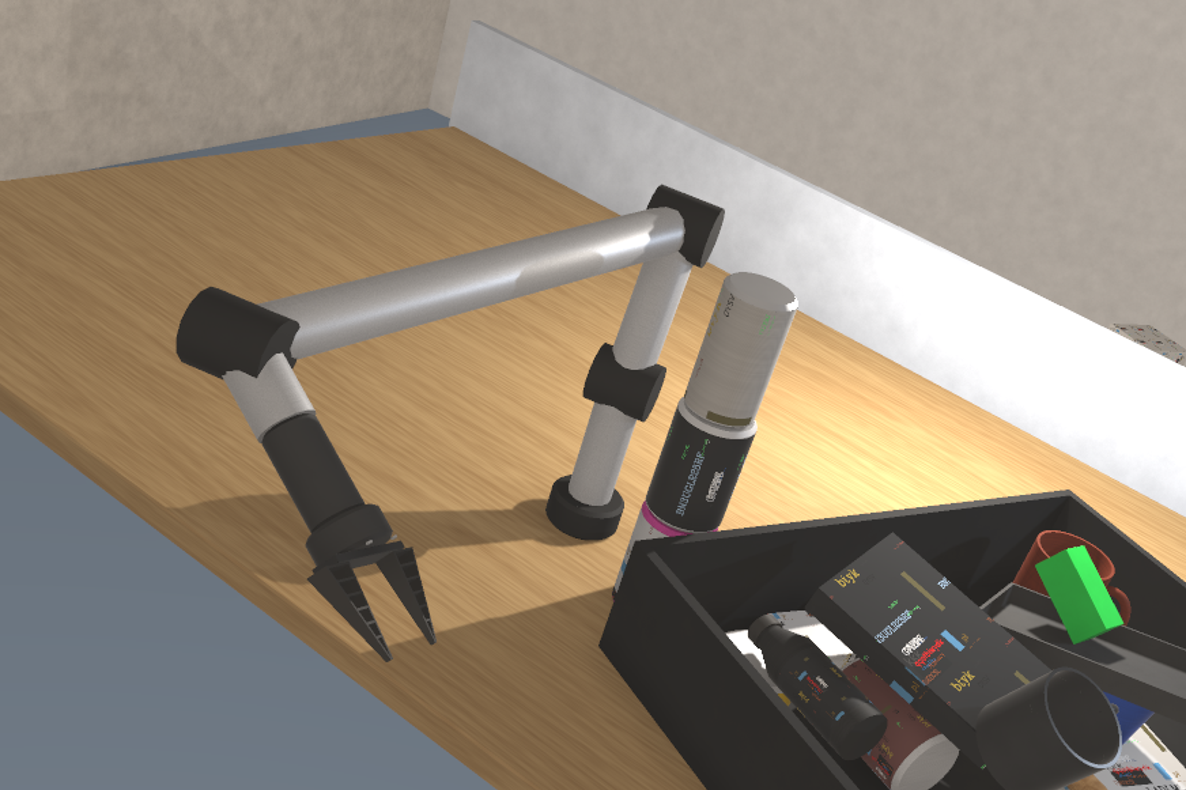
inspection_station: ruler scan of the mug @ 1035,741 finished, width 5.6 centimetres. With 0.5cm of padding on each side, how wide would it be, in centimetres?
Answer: 6.6cm.
